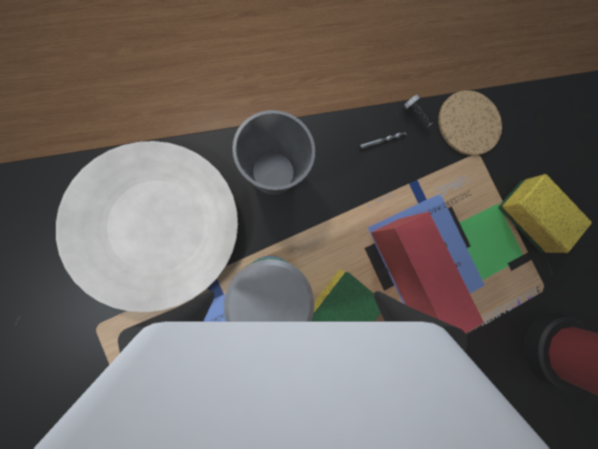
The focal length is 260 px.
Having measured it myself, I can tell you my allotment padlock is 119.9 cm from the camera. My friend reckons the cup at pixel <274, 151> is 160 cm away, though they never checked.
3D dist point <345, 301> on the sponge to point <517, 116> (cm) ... 36.6
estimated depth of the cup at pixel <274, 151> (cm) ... 31.3
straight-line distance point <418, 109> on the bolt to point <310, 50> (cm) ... 124.5
